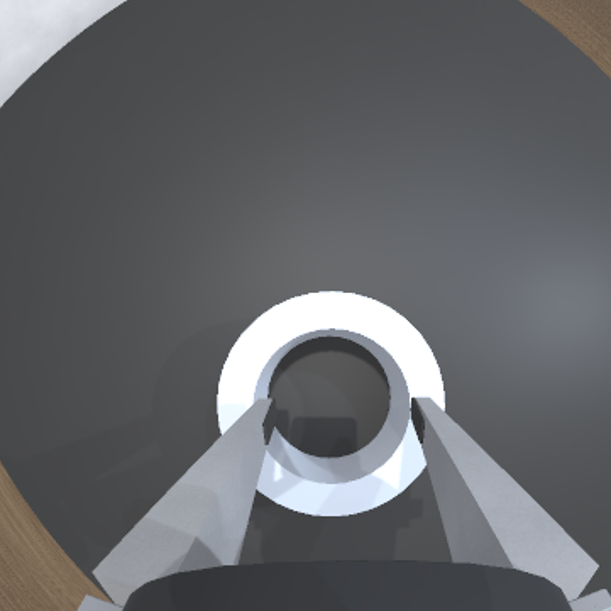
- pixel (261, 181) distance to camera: 232 mm
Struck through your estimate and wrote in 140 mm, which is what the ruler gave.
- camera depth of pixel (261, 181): 140 mm
